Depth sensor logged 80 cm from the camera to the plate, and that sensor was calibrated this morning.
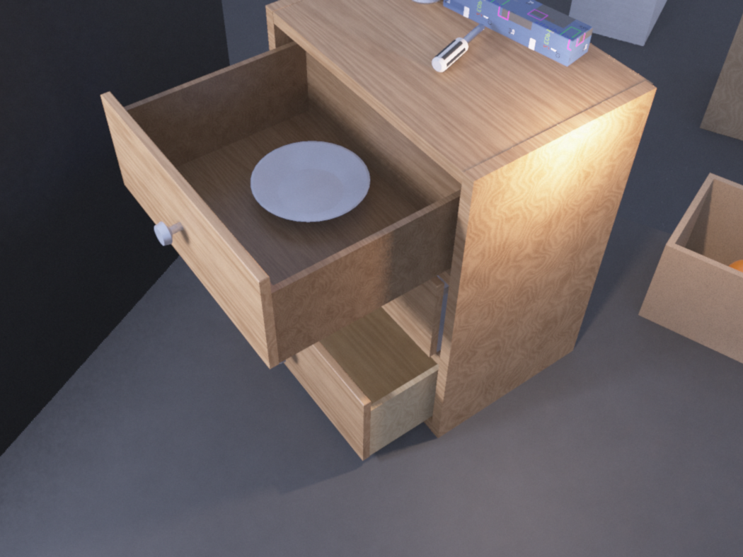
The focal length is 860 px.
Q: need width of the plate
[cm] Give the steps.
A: Distance = 80.0 cm (from the question)
Edges: (250, 181), (369, 181)
Apparent size = 369 − 250 = 119 px
Actual size = distance × apparent size / focal length = 80.0 × 119 / 860 = 11.1 cm
